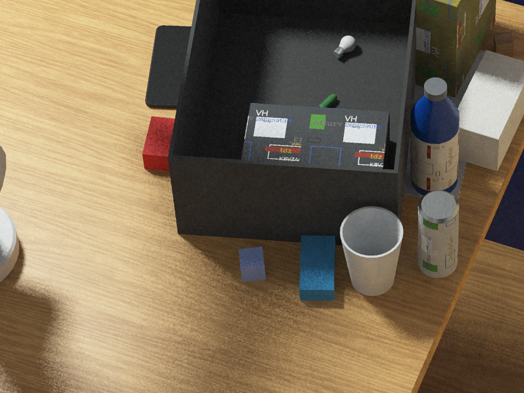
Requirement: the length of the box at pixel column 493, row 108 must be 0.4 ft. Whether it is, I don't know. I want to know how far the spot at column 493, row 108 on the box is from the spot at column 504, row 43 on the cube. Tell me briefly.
Estimated: 0.5 ft.

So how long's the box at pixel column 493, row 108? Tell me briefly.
Roughly 0.5 ft.

